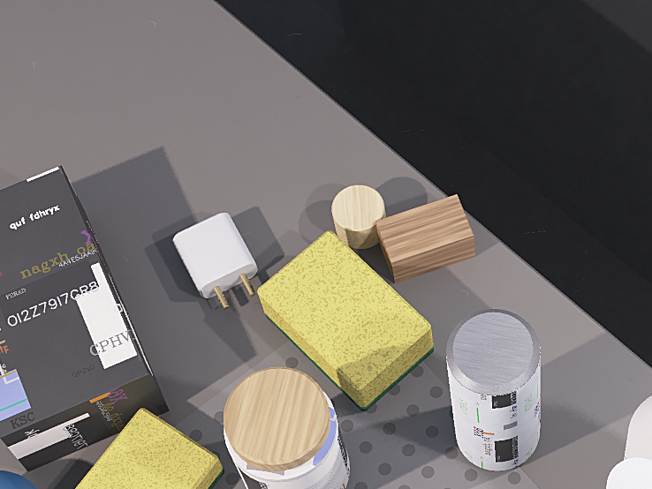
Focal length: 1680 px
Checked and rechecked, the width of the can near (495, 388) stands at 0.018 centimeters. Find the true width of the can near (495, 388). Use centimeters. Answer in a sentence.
About 5.1 centimeters, going by the photo. Is 0.018 centimeters a typo?

